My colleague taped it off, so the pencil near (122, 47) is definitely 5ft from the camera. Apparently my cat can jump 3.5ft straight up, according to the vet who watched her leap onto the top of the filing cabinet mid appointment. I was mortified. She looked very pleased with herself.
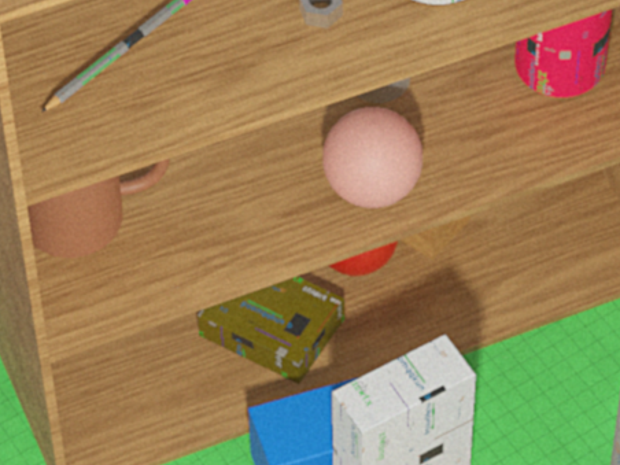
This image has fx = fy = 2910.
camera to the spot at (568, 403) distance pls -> 6ft.
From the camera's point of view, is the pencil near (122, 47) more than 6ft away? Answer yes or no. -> No.
